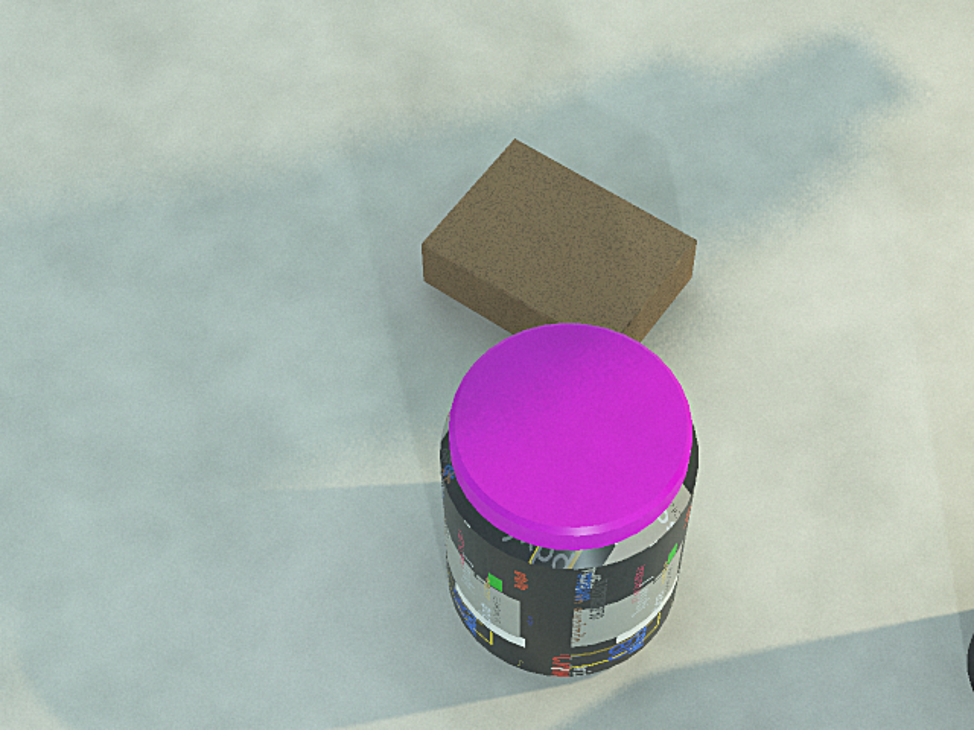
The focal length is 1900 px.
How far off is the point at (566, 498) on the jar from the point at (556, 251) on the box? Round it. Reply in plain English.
Estimated: 19cm.
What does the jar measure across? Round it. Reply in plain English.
8cm wide.
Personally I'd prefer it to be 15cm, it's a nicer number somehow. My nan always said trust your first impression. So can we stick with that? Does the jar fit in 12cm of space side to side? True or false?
True.
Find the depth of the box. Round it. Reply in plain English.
It's about 79cm away.
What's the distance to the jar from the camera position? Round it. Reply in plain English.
Depth: 62cm.
